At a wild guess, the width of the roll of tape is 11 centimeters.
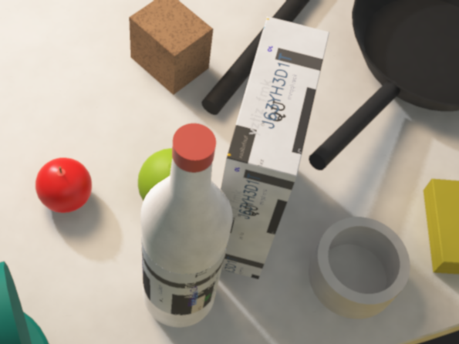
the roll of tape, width 9.6 centimeters
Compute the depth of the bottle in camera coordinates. 54.5 centimeters
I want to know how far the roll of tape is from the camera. 76.8 centimeters
